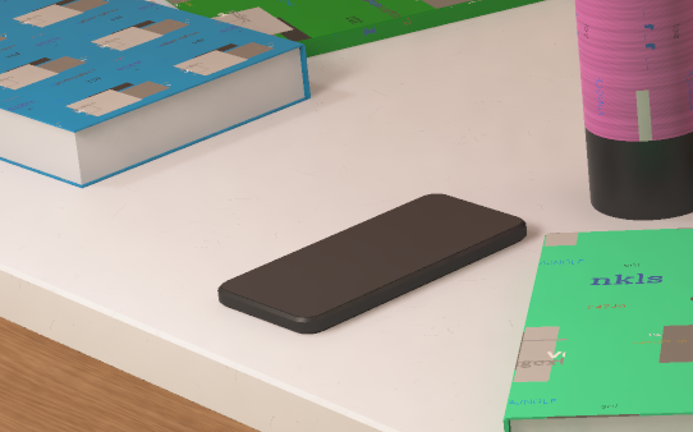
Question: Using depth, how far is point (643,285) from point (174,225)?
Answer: 0.3 m

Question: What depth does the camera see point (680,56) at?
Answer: 1.5 m

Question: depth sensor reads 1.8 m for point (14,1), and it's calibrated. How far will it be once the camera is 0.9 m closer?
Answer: 0.9 m

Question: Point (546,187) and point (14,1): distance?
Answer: 0.4 m

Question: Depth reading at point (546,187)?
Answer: 1.5 m

